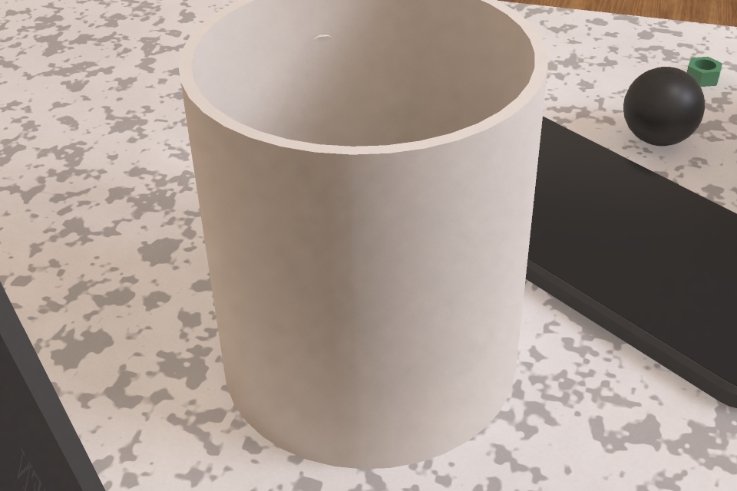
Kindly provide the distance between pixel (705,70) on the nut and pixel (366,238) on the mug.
25.1 centimetres.
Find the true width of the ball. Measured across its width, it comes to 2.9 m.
2.9 m can't be right. It looks like about 2.9 centimetres.
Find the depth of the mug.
22.3 centimetres.
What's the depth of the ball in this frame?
37 centimetres.
